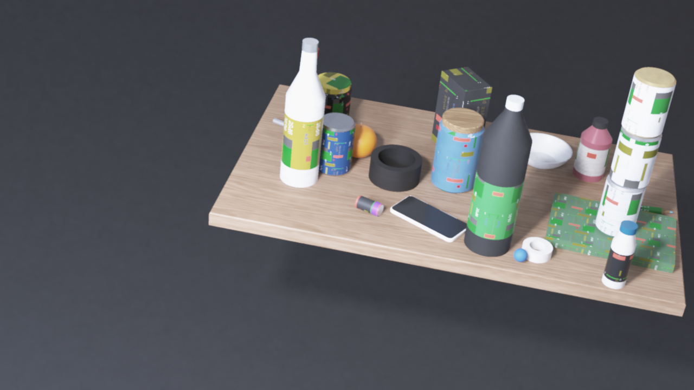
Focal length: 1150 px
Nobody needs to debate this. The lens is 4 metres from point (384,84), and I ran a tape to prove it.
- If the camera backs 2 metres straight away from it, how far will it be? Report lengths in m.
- 6 metres
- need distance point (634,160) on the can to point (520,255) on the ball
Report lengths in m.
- 0.27 metres
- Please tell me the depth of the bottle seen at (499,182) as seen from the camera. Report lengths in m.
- 2.03 metres
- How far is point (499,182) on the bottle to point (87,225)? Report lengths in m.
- 1.49 metres
